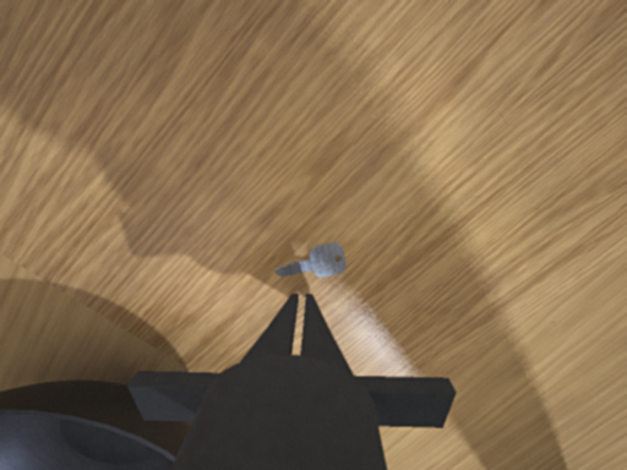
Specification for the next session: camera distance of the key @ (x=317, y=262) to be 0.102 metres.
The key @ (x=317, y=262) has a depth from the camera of 0.128 metres.
